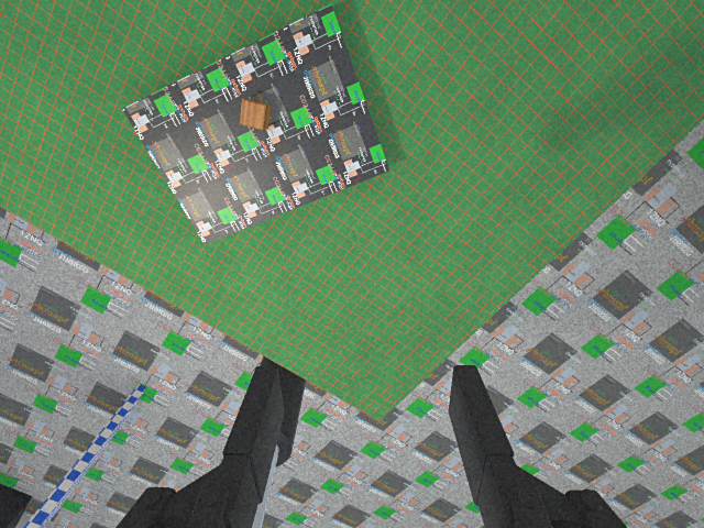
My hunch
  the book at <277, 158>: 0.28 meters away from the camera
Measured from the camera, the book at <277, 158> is 0.331 meters away.
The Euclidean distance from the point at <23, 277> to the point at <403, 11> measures 1.66 meters.
